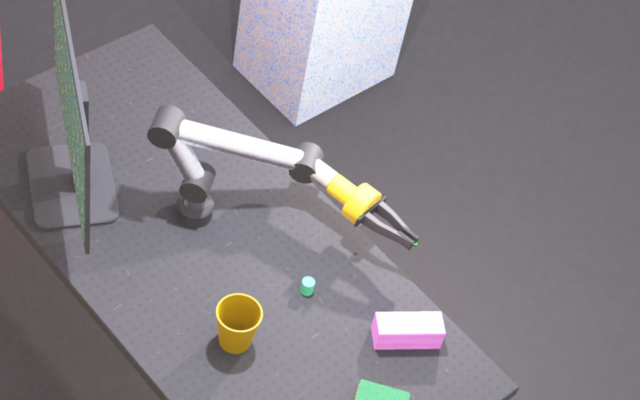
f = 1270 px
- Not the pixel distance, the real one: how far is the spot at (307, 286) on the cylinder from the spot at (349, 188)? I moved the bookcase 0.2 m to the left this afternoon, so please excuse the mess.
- From the spot at (307, 286) on the cylinder to the spot at (349, 188) it is 0.22 m.
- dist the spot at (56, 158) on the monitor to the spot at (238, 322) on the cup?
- Straight-line distance, the spot at (56, 158) on the monitor to the spot at (238, 322) on the cup: 0.55 m.
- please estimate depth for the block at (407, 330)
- The distance from the camera to the block at (407, 330) is 2.46 m.
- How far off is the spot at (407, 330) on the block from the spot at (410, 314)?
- The distance from the spot at (407, 330) on the block to the spot at (410, 314) is 0.04 m.
